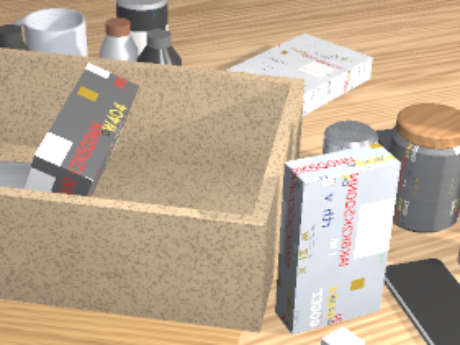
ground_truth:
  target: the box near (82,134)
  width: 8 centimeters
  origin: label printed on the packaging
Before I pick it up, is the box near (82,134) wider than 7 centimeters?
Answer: Yes
